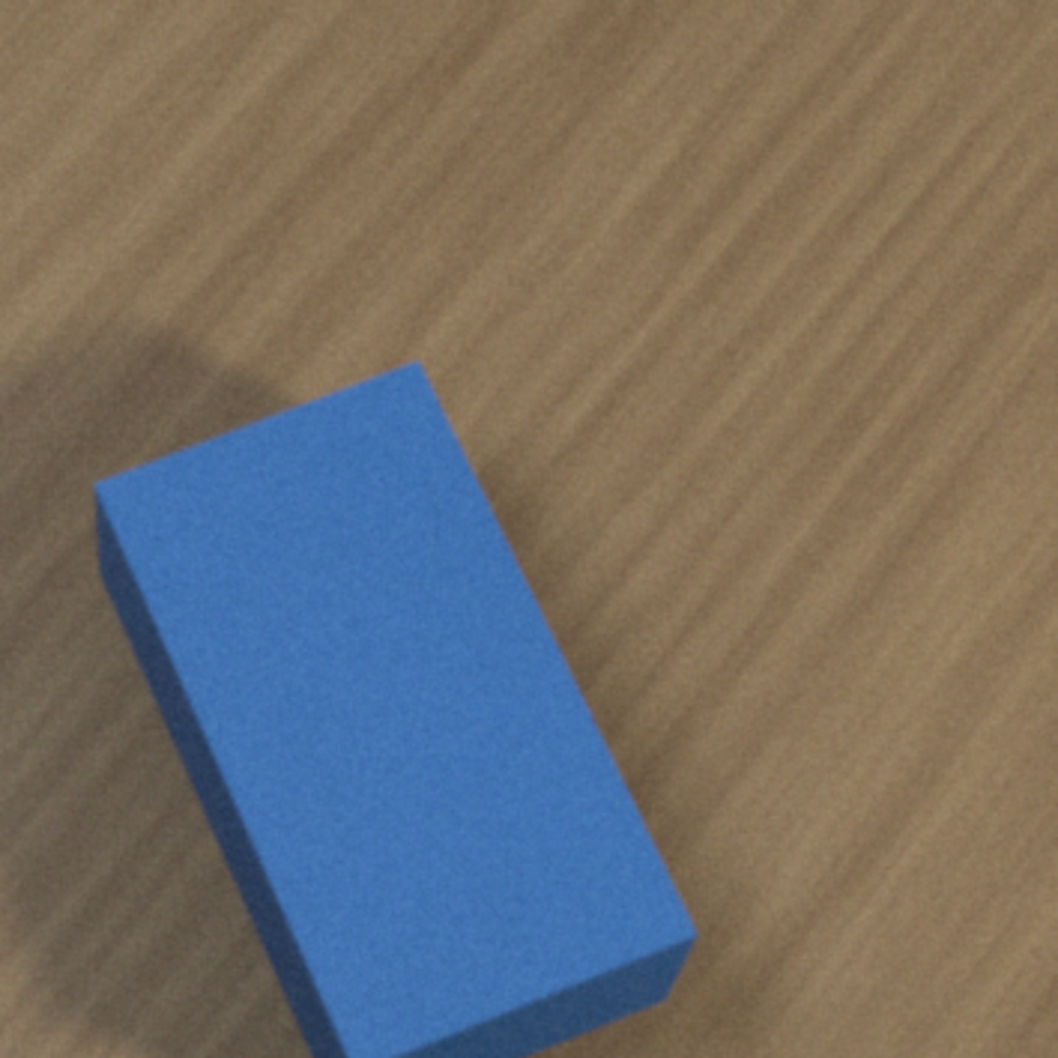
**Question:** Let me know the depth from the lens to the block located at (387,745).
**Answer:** 34.8 cm.

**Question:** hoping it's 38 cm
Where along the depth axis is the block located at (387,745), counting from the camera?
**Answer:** 34.8 cm.

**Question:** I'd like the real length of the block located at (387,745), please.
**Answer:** 7 cm.

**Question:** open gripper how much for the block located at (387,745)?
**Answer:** 4.1 cm.

